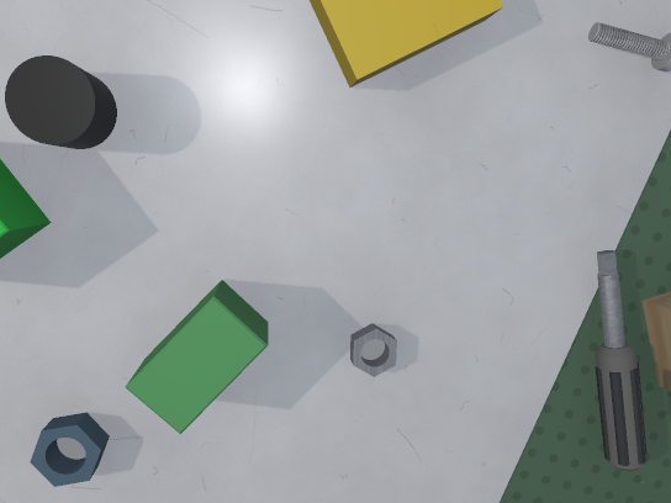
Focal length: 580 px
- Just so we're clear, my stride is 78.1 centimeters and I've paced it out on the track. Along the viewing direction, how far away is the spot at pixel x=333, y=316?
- 26 centimeters
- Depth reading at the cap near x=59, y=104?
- 20.7 centimeters
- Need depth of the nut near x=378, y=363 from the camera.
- 25.8 centimeters
